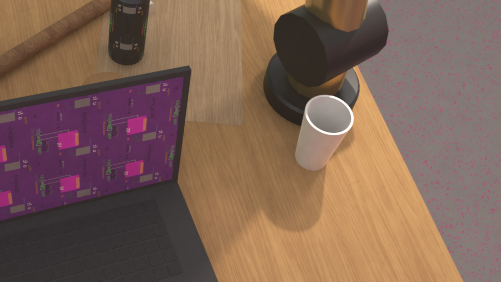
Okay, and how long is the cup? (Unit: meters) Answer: about 0.11 m
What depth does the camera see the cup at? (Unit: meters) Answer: about 1.071 m
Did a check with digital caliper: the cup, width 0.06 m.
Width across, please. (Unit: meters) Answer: 0.06 m
